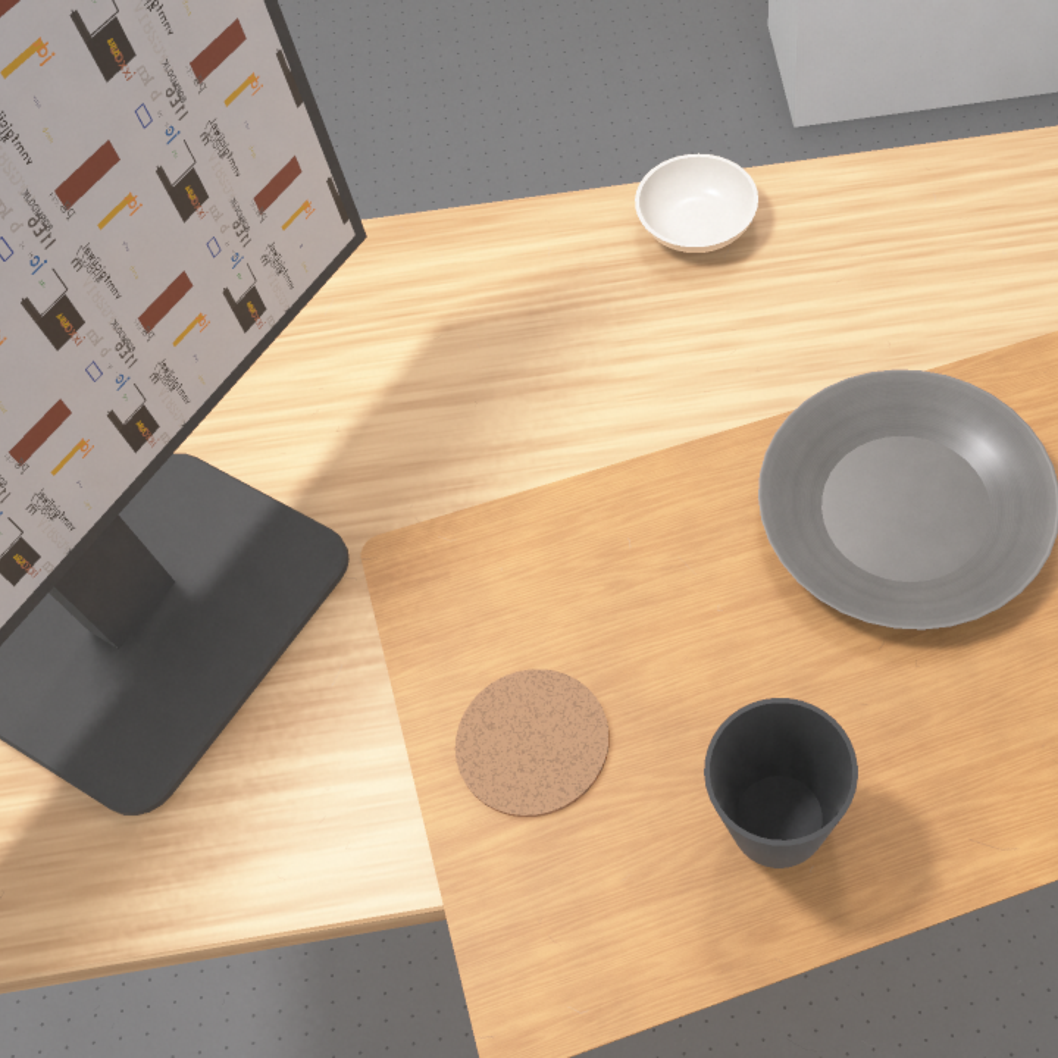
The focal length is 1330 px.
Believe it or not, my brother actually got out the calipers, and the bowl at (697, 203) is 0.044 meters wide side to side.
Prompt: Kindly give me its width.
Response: 0.044 meters.

